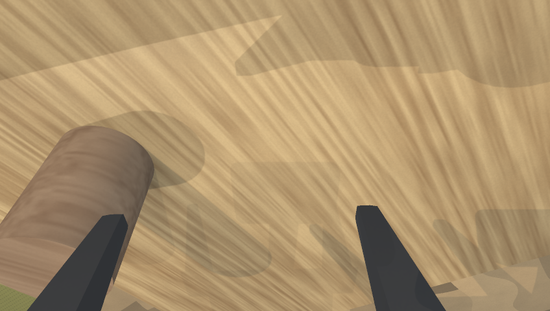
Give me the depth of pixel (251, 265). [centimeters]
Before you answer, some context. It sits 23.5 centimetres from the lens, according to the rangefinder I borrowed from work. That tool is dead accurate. 23.5
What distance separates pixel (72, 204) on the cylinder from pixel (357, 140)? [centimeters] 11.6
